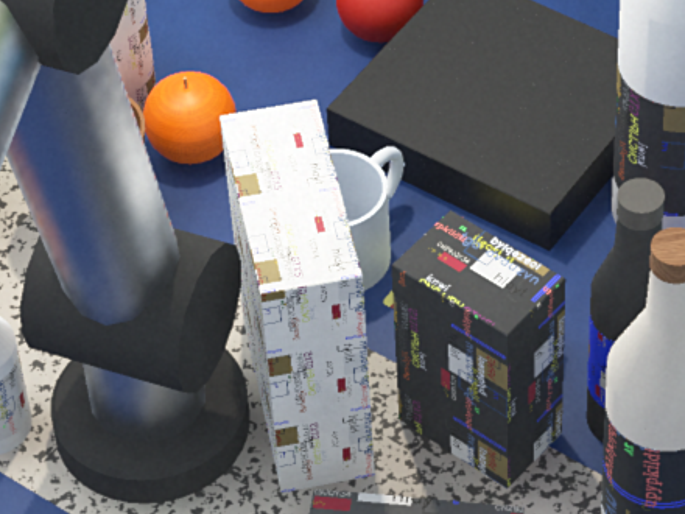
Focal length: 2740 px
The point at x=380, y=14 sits 2.12 m from the camera.
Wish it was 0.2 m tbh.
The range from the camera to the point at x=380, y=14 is 2.12 m.
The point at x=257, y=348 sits 1.87 m from the camera.
